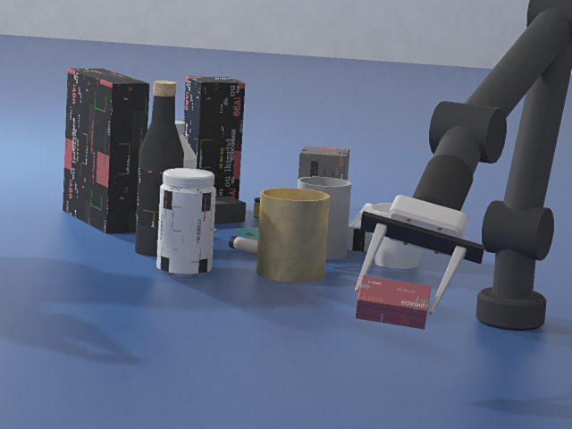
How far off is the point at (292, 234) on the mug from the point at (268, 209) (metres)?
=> approximately 0.05 meters
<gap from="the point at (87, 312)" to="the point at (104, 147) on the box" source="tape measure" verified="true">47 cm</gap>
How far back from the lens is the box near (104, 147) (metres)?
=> approximately 2.41 meters
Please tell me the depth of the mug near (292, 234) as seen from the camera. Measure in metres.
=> approximately 2.19 meters
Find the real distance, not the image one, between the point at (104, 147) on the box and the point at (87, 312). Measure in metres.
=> 0.47 meters
